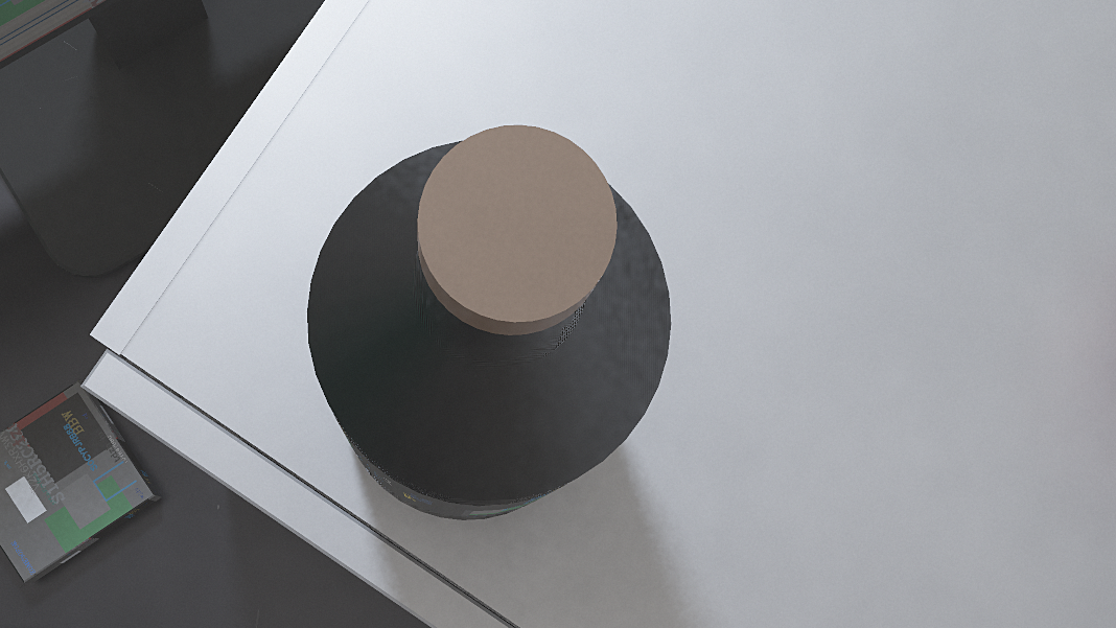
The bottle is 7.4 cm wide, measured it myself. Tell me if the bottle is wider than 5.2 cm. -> yes
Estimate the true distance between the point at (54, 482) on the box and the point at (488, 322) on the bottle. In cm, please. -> roughly 74 cm
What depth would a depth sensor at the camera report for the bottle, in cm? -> roughly 29.8 cm
